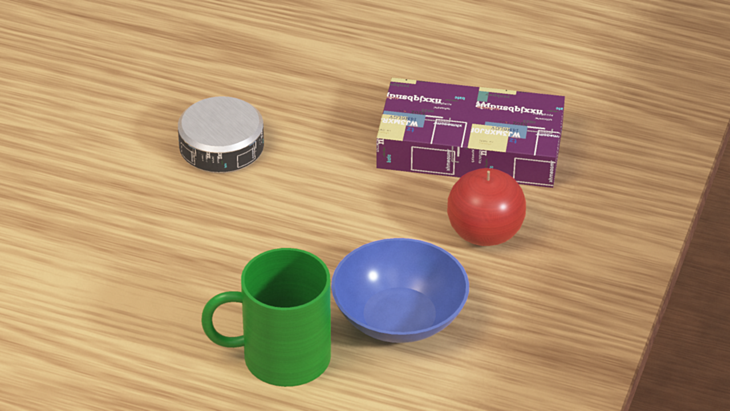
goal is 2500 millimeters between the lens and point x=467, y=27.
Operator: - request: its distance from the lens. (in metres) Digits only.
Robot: 2.37
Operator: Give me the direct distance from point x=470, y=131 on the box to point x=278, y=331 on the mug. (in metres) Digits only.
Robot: 0.35
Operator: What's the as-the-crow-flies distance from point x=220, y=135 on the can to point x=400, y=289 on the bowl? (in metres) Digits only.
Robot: 0.26
